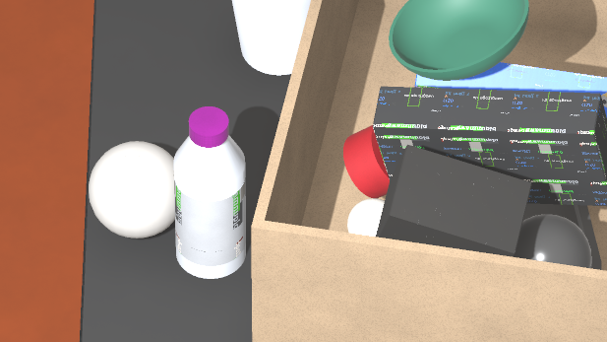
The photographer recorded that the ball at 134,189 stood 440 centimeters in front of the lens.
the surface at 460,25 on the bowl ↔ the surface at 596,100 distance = 21 centimeters
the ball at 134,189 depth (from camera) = 440 centimeters
